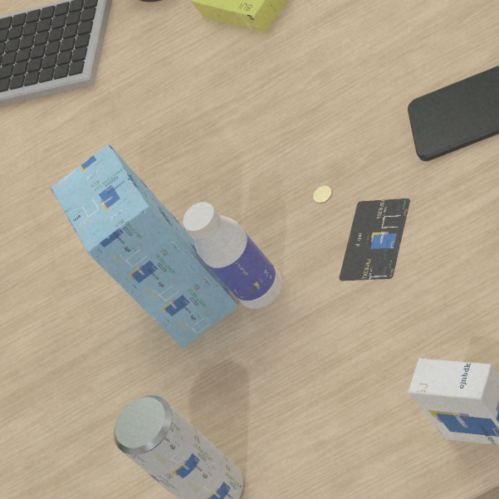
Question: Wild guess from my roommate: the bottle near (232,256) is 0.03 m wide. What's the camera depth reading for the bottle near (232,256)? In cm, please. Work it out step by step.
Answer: True size ≈ 4.3 cm
Edge pixels: (212, 270), (250, 238)
Size in the image = √((250 − 212)² + (270 − 238)²) = 50 px
Focal length ≈ 1640 px
Depth = focal length × true size / size in the image = 1640 × 4.3 / 50 = 141.0 cm
